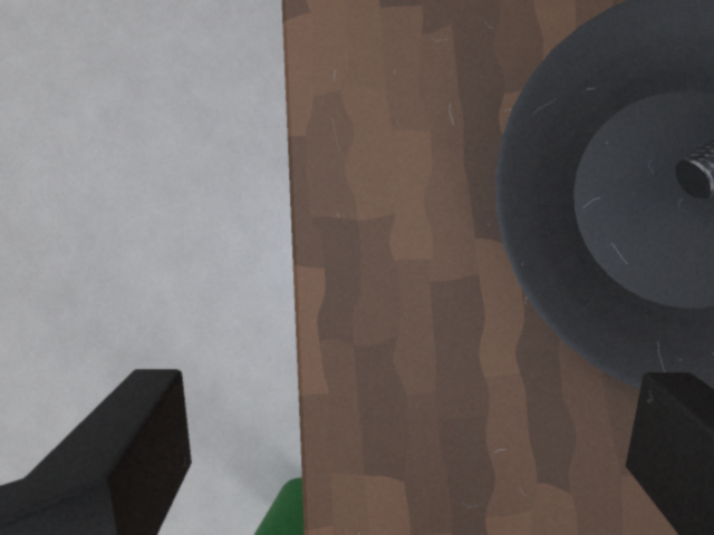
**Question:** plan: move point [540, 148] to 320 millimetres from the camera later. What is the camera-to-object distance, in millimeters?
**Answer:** 184

